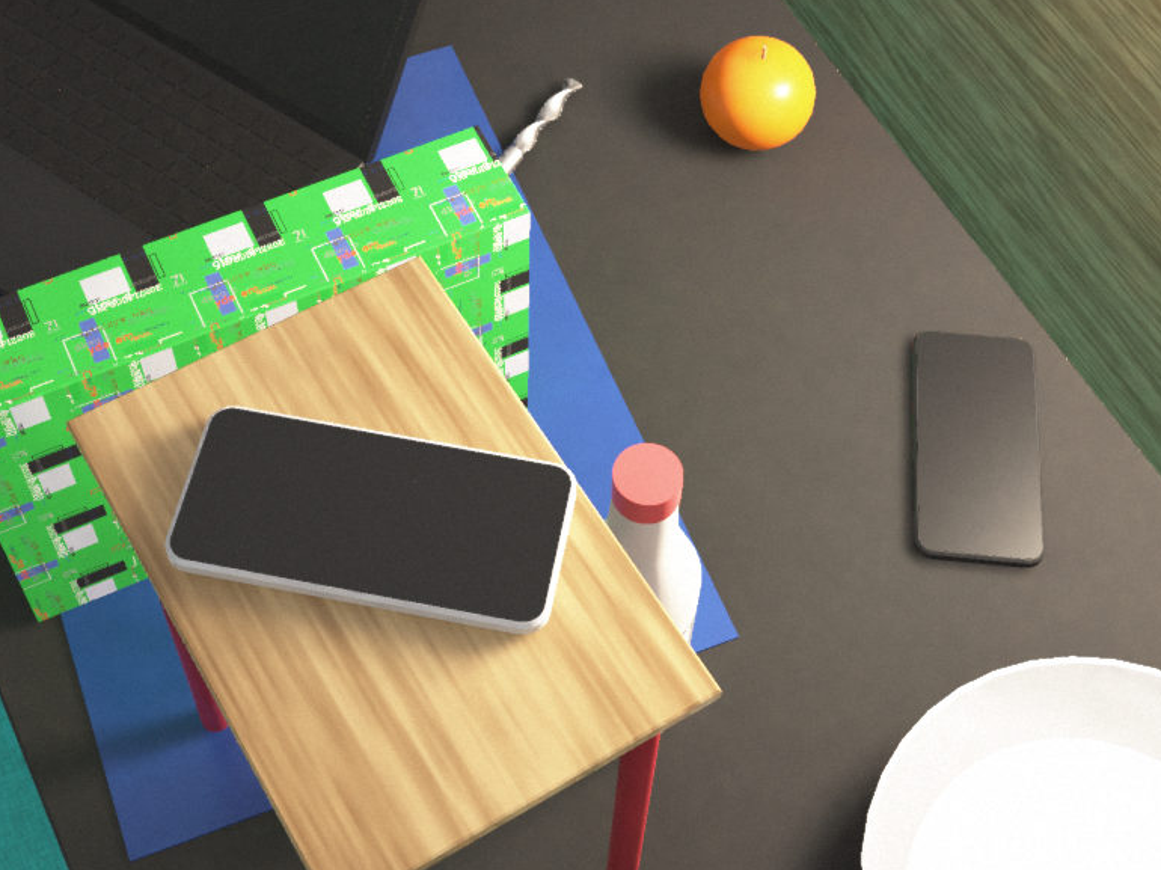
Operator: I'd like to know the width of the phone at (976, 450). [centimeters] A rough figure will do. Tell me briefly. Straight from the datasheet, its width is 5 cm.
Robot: 5 cm wide.
